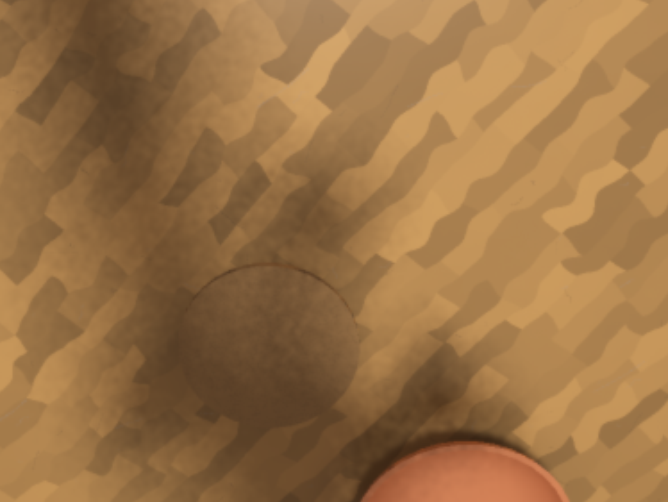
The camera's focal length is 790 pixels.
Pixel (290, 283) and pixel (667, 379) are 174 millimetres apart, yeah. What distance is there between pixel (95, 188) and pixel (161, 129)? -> About 38 millimetres
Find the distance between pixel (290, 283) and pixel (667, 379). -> 174 millimetres
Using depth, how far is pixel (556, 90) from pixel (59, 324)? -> About 228 millimetres
